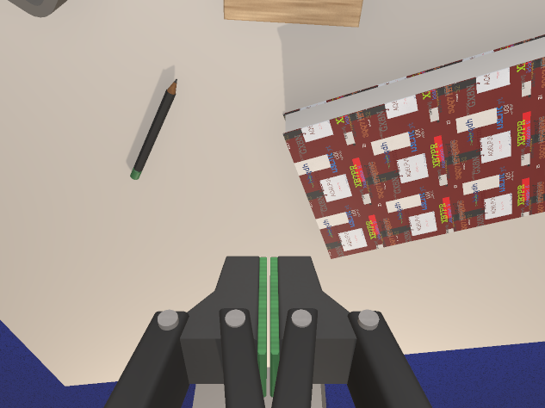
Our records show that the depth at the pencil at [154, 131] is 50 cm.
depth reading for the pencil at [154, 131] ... 50 cm
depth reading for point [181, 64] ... 46.1 cm
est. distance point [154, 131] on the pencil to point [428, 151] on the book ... 29.6 cm
